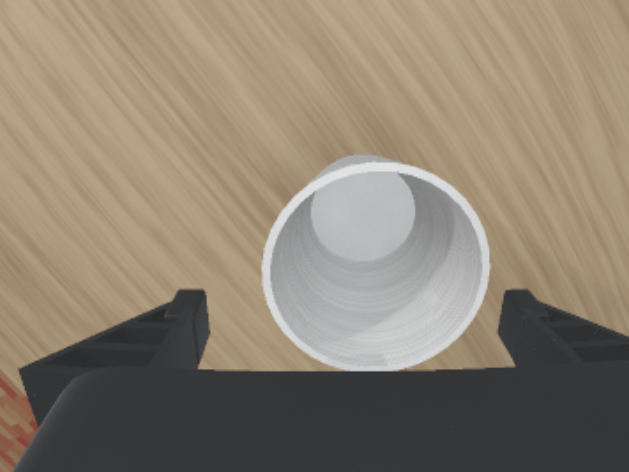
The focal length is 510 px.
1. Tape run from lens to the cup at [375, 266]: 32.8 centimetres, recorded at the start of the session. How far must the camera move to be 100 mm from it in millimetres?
228 mm
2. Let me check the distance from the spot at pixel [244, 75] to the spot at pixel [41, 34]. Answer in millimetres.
144 mm
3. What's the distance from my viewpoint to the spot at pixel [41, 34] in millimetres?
290 mm
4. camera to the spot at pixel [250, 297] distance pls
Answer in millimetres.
351 mm
